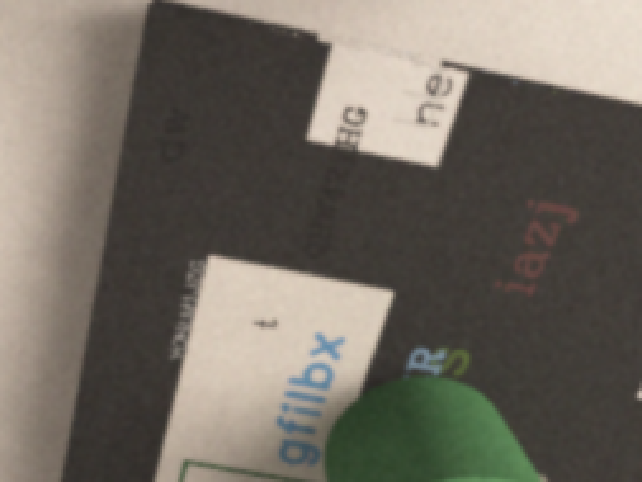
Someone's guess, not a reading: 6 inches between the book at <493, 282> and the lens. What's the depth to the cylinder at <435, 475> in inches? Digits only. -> 5.7
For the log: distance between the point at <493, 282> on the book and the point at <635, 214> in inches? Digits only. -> 1.2
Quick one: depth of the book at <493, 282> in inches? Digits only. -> 6.7
